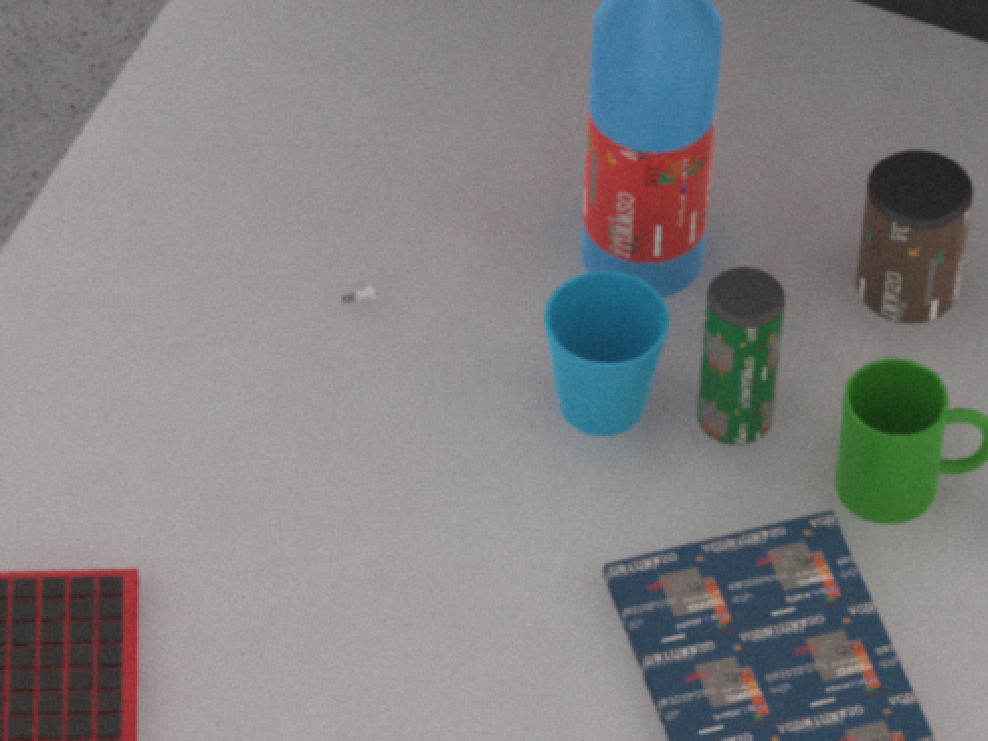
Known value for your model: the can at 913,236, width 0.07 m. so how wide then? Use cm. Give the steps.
Real size ≈ 7.0 cm (as stated)
There's nothing to calculate: the width is 7.0 cm.
